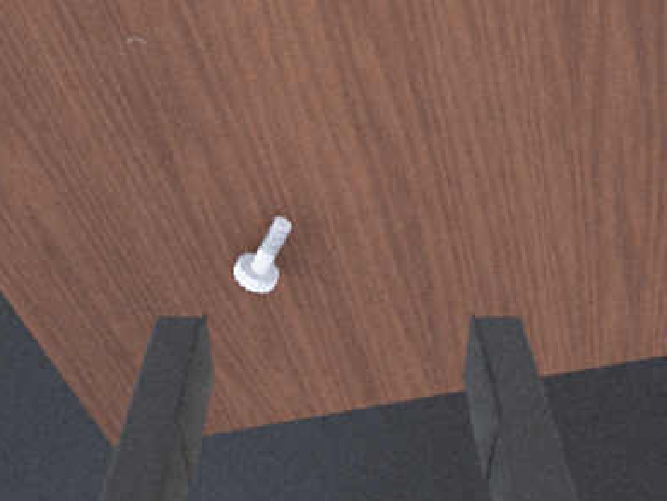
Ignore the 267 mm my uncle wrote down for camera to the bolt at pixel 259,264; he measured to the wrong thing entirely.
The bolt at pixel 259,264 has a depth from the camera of 317 mm.
